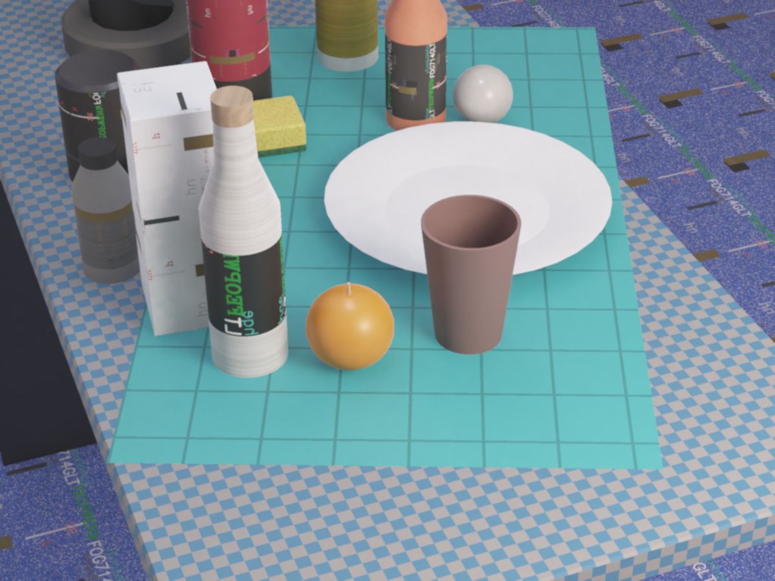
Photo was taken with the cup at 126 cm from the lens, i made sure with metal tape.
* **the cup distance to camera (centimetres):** 126
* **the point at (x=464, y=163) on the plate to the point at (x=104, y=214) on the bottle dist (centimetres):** 35
